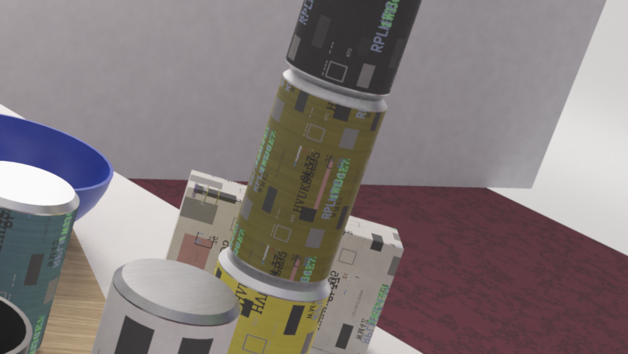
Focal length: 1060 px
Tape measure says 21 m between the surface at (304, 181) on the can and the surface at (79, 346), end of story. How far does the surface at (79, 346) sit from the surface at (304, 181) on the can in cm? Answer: Roughly 21.2 cm. The 21 m figure must have the wrong number or unit.
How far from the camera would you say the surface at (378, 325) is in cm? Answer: 328 cm.
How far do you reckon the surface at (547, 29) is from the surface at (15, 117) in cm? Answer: 449.4 cm.
